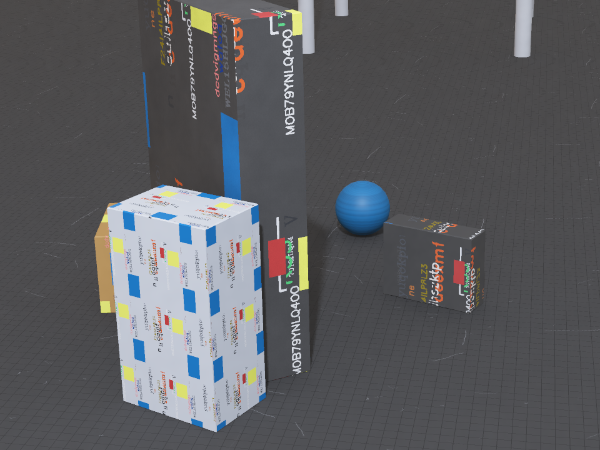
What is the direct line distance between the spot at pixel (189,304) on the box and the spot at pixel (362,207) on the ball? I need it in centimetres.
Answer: about 39.8 centimetres
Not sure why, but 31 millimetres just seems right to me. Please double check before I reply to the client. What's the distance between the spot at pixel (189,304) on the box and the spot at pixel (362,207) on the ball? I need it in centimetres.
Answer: about 39.8 centimetres
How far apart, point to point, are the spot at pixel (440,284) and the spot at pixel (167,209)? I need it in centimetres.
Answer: about 30.7 centimetres
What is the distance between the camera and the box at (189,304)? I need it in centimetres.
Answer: about 82.5 centimetres
